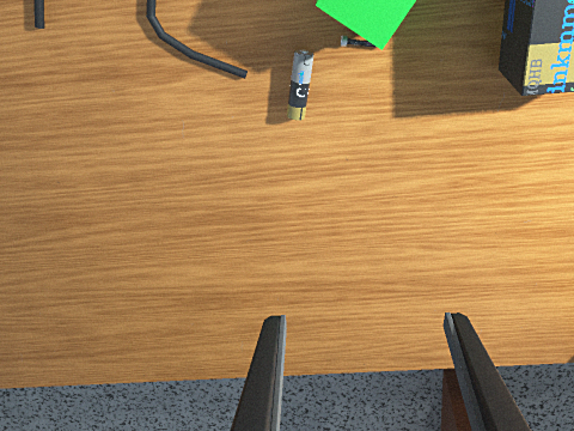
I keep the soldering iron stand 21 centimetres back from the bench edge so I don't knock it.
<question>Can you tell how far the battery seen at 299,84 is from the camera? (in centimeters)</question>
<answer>37 centimetres.</answer>
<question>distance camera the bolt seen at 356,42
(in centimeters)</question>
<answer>35.7 centimetres.</answer>
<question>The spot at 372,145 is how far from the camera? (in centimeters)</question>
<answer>40.6 centimetres.</answer>
